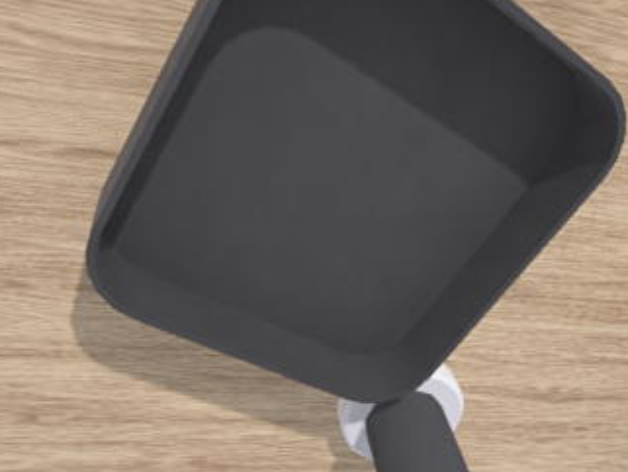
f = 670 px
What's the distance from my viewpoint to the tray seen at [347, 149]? I'd estimate 37.8 centimetres.
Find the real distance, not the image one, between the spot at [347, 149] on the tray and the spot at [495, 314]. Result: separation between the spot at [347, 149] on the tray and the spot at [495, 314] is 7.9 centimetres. 7.9 centimetres, as you mentioned.
